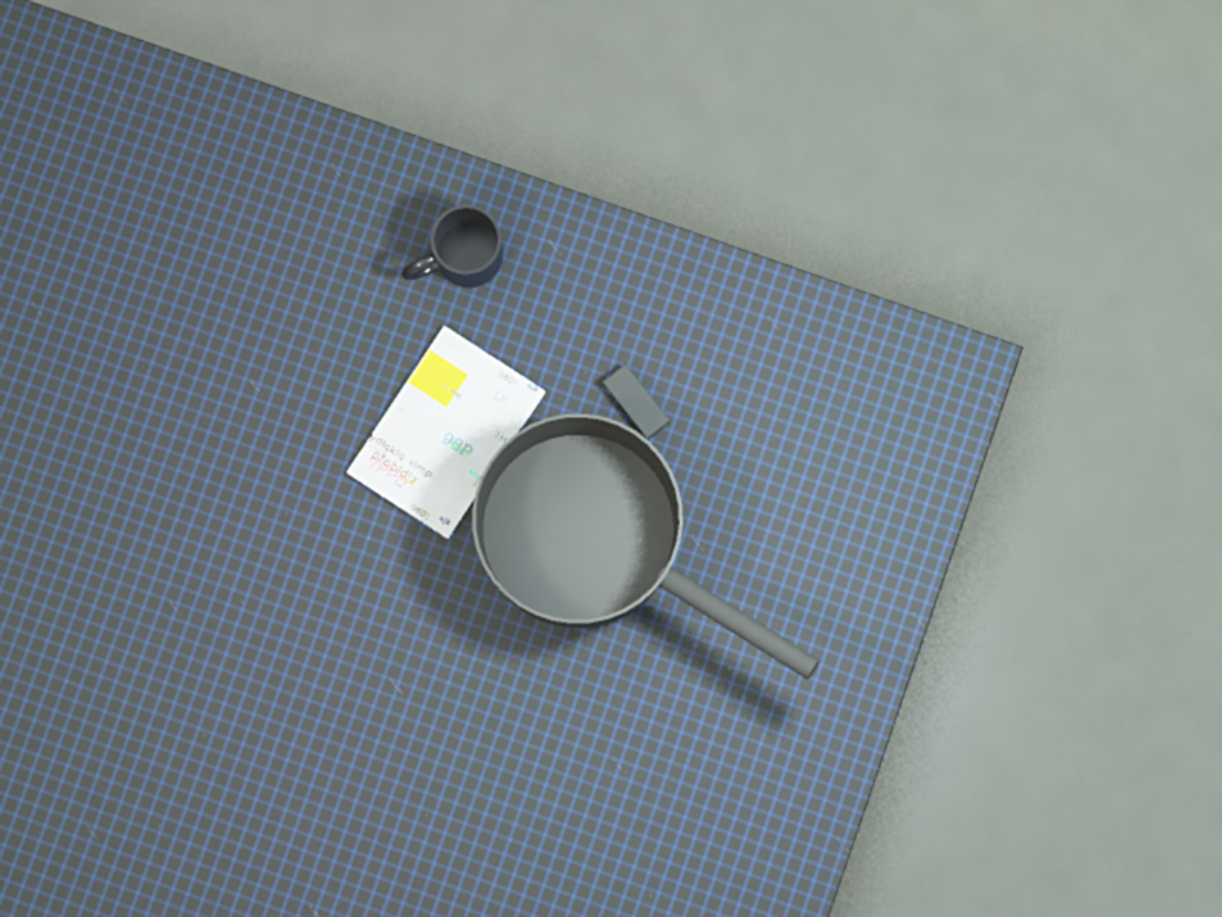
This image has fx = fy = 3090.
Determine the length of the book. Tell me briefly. Approximately 0.6 feet.
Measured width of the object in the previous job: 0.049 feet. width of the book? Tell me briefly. Something like 0.4 feet.
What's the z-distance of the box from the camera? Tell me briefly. That's 10 feet.
